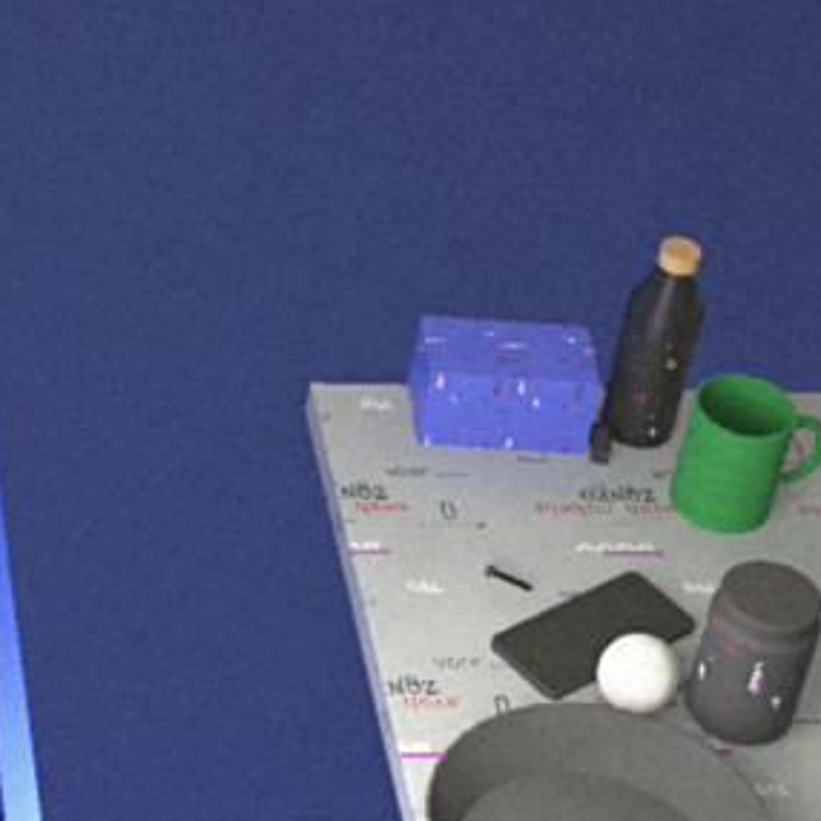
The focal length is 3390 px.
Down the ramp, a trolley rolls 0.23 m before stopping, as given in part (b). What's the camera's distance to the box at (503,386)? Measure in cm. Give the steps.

Real span ≈ 14.6 cm
Opposite edges: (408, 378), (597, 392)
Span in pixels = √((597 − 408)² + (392 − 378)²) = 190 px
Depth = focal length × real span ÷ span in pixels = 3390 × 14.6 ÷ 190 = 260.5 cm
